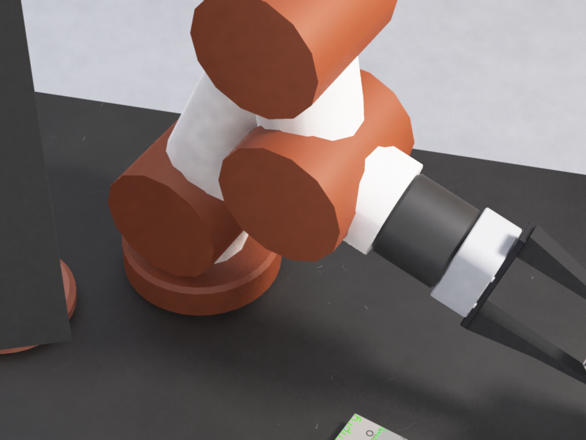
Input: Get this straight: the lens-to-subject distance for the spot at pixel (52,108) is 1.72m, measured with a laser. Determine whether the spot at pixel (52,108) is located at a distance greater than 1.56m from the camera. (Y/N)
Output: Y
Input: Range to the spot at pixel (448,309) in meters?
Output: About 1.51m
